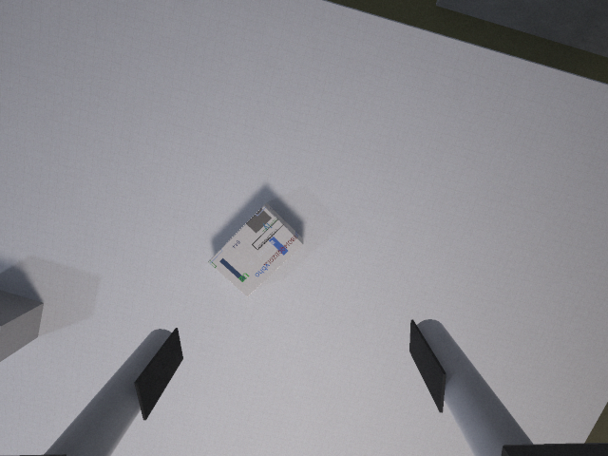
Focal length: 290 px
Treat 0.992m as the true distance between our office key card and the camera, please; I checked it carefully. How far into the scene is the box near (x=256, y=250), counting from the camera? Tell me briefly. Somewhere near 0.318m.
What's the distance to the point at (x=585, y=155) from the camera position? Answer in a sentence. It's roughly 0.319m from the lens.
